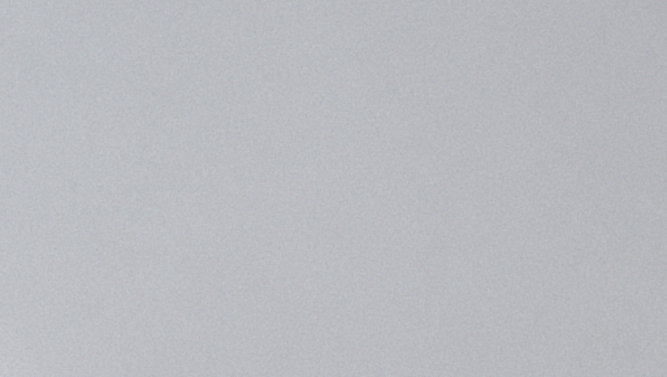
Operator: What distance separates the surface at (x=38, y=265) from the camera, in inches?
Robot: about 10.8 inches
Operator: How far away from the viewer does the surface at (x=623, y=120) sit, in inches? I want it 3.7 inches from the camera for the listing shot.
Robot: about 12.3 inches
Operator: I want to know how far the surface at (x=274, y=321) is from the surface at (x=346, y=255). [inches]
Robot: about 1.2 inches
